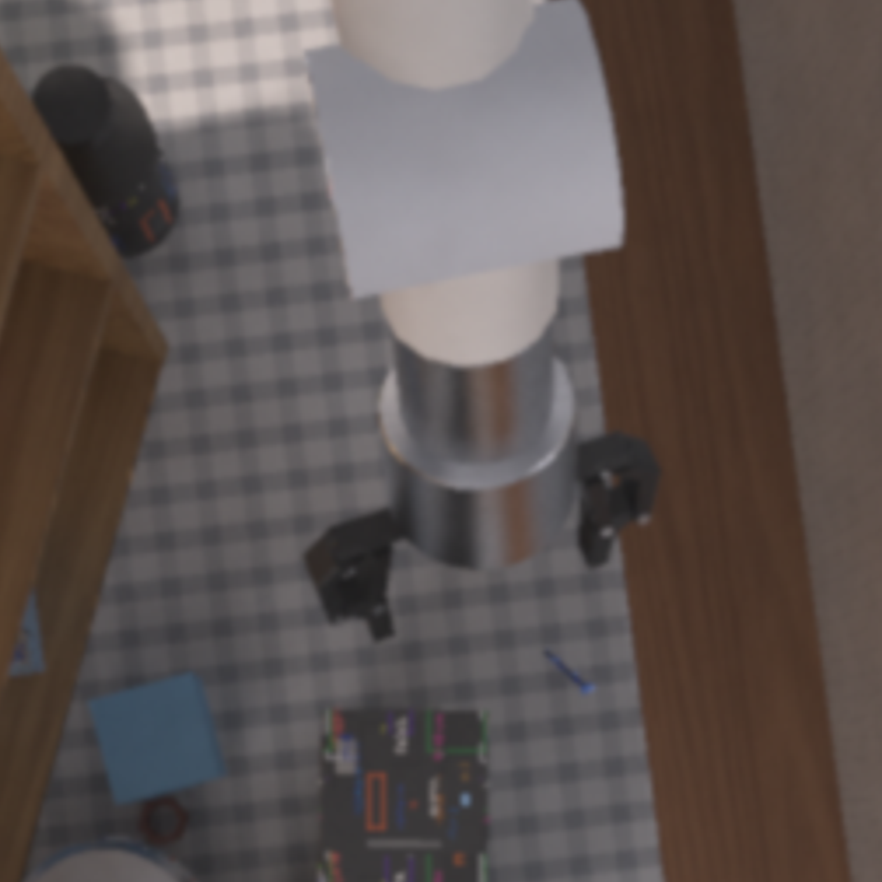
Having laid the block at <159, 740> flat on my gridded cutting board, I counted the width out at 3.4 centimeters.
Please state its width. You said it's 3.4 centimeters.
